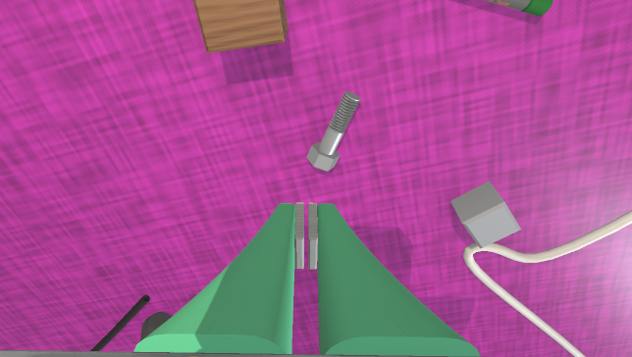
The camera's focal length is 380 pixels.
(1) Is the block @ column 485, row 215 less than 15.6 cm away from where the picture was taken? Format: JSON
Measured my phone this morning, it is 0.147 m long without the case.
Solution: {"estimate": false}
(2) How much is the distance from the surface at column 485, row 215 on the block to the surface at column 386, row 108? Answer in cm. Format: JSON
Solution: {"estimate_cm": 6.9}
